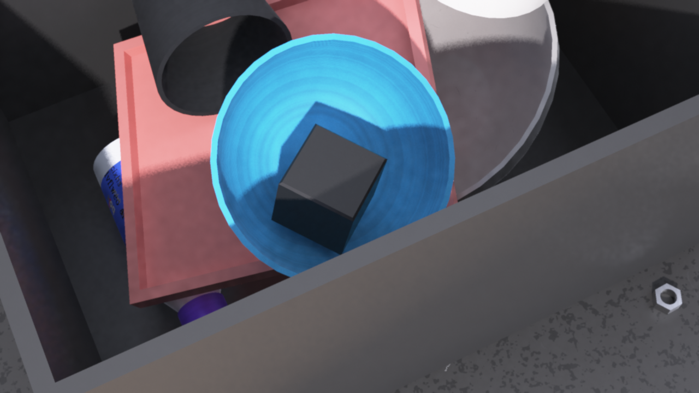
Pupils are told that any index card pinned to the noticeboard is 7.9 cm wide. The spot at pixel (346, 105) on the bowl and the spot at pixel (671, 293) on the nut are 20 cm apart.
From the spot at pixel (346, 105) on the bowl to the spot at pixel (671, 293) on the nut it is 20 cm.
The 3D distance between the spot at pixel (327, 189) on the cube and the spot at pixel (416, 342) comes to 8.8 cm.
